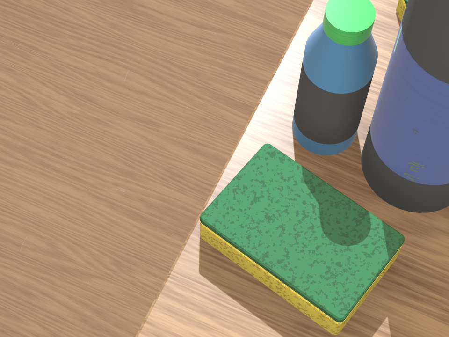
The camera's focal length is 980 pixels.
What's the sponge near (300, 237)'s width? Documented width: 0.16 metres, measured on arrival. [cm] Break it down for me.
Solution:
Real size = 16.0 cm, as given
Answer: 16.0 cm
